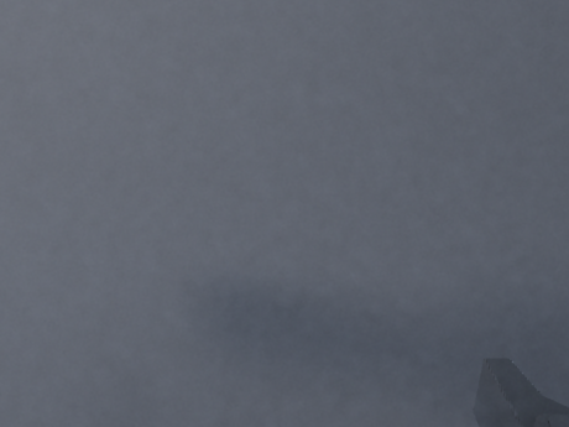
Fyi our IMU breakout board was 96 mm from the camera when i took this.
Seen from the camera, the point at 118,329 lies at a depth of 181 mm.
